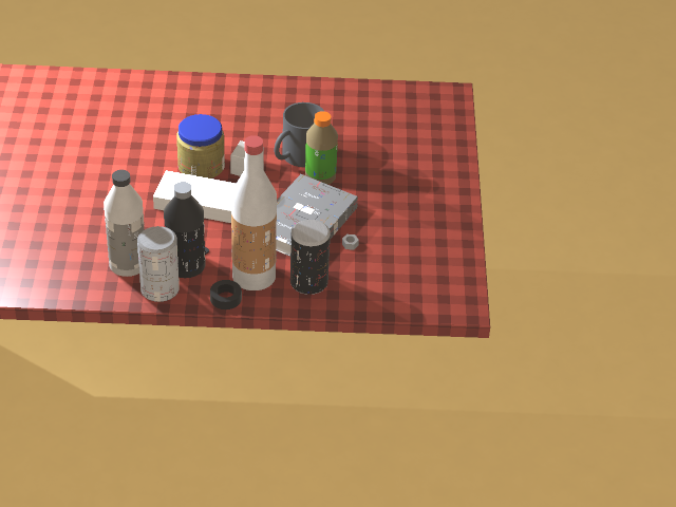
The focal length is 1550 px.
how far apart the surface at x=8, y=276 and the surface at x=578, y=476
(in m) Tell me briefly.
Straight-line distance, the surface at x=8, y=276 to the surface at x=578, y=476: 1.43 m.
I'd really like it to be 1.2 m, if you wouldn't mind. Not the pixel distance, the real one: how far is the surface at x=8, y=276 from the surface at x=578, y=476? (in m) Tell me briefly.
As the crow flies, the surface at x=8, y=276 to the surface at x=578, y=476 is 1.43 m.
